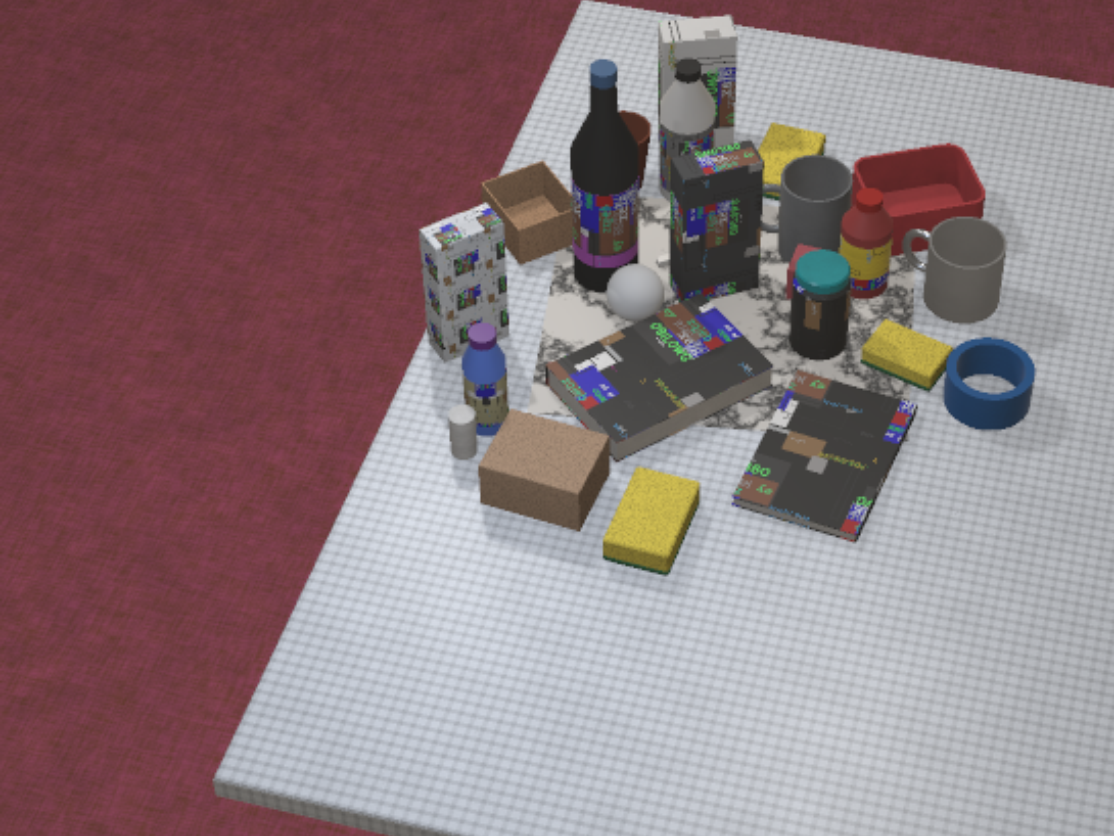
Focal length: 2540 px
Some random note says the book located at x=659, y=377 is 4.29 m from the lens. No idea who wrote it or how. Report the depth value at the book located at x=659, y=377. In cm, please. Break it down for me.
Physical size ≈ 21.3 cm
Endpoints: (576, 416), (741, 335)
Apparent size = √((741 − 576)² + (416 − 335)²) = 184 px
Distance = focal length × physical size / apparent size = 2540 × 21.3 / 184 = 294.0 cm
